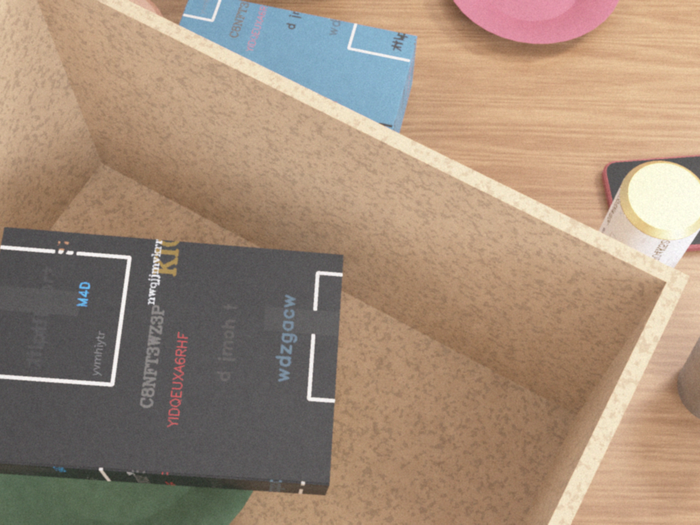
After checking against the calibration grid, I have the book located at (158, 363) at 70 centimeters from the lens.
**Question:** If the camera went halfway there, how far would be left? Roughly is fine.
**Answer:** 35 centimeters

